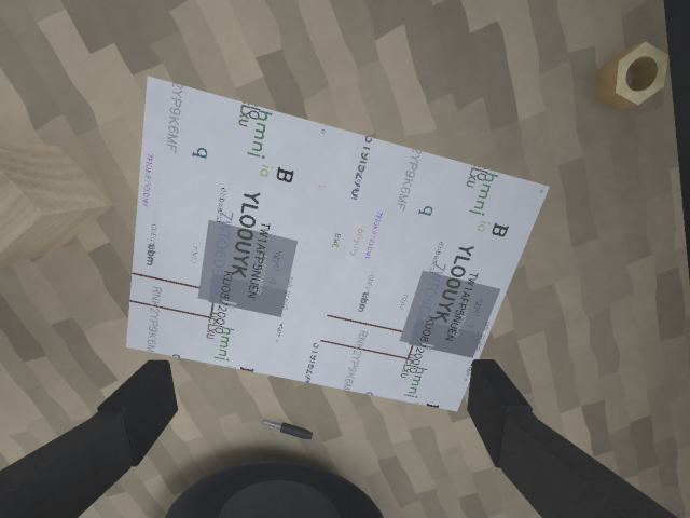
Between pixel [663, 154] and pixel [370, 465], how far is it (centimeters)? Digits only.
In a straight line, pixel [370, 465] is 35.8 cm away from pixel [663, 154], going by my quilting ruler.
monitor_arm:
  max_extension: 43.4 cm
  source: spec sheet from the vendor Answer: 35.8
